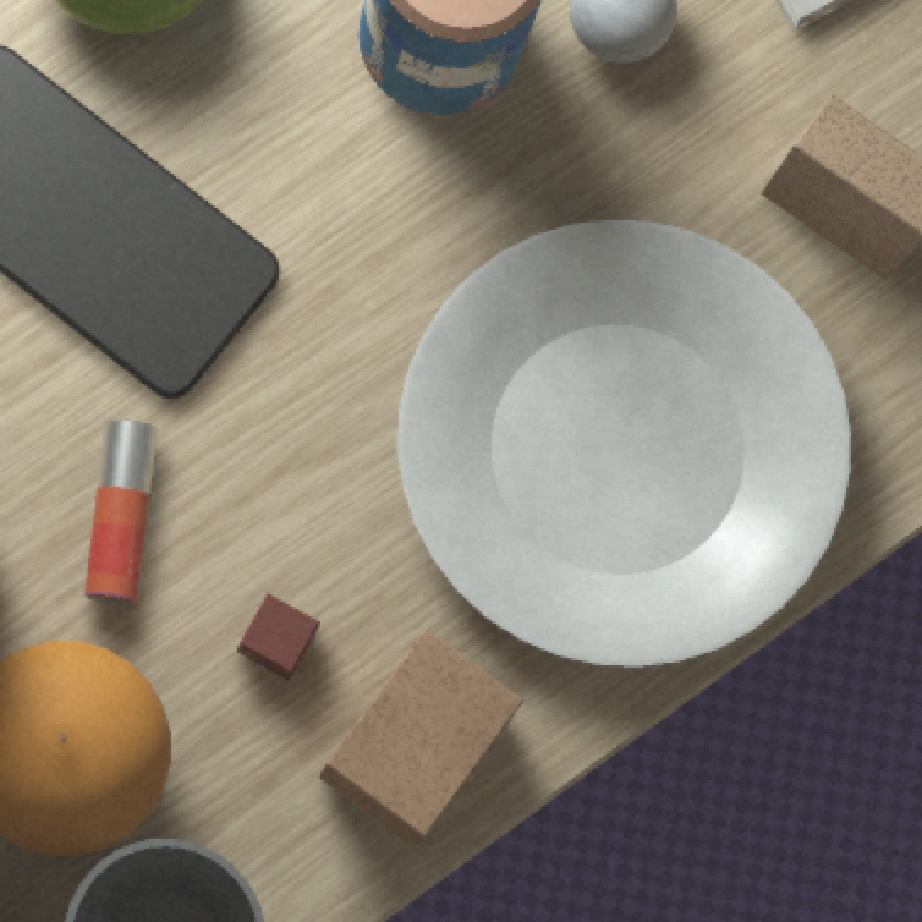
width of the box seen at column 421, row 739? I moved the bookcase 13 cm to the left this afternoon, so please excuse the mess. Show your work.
Distance ≈ 154.9 cm
Edges: (373, 704), (469, 775)
Apparent span = √((469 − 373)² + (775 − 704)²) = 119 px
Focal length ≈ 4110 px
Physical span = distance × apparent span ÷ focal length = 154.9 × 119 ÷ 4110 = 4.5 cm
